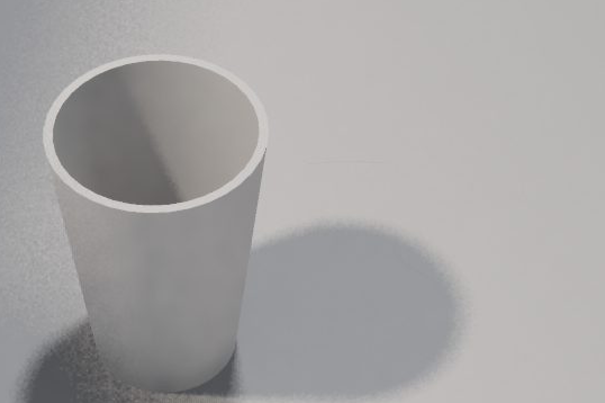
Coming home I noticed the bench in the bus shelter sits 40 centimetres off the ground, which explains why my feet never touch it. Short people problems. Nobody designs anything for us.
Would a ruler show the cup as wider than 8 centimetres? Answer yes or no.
no
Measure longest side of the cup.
11.6 centimetres
